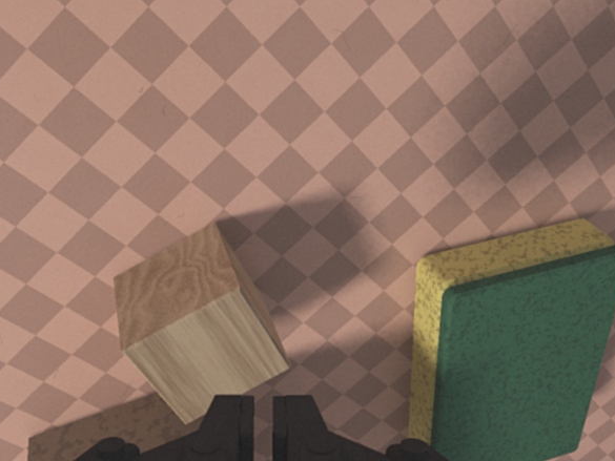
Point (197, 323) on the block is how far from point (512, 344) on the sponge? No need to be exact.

4 inches

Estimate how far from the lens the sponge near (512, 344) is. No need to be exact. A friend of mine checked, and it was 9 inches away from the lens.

9 inches

